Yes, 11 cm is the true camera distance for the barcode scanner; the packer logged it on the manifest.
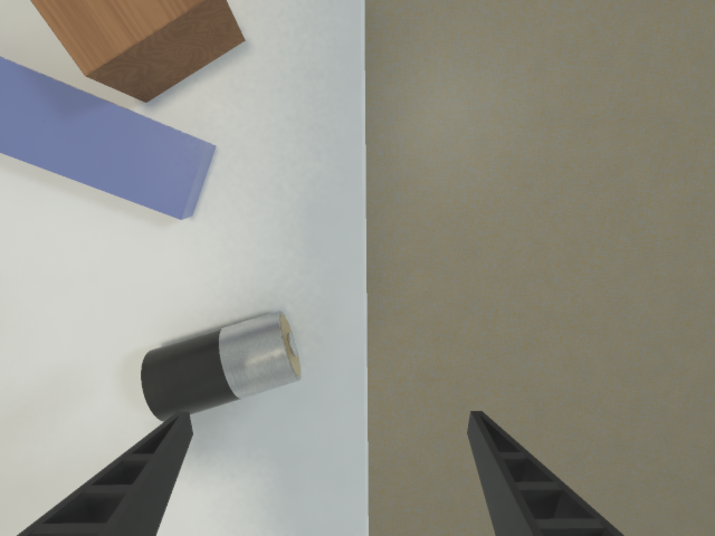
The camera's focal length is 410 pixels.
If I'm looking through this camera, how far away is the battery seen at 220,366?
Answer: 16.9 cm.
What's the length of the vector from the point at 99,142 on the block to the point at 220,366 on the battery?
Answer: 10 cm.
